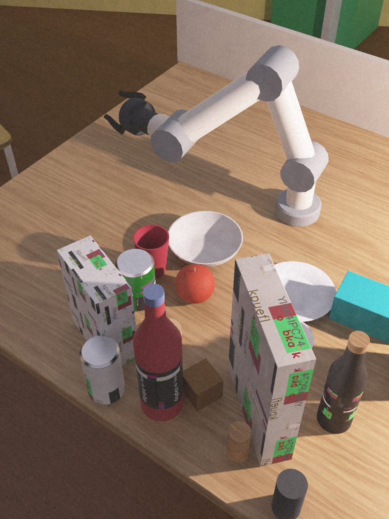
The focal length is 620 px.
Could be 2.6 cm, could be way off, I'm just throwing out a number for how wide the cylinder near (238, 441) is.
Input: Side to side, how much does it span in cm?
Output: 3.5 cm
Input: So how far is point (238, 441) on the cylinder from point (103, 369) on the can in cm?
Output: 24.6 cm
